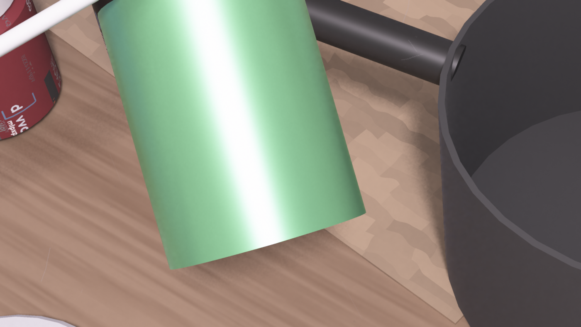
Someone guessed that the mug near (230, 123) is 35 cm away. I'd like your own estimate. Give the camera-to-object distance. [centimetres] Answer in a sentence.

The mug near (230, 123) sits about 36.8 cm away.

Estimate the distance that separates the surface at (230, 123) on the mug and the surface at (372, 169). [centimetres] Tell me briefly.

Straight line: 27.2 cm.

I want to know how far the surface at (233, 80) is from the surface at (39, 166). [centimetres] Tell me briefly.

Somewhere around 32 cm.

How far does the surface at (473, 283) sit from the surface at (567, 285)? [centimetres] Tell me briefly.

Looks like 7.4 cm.

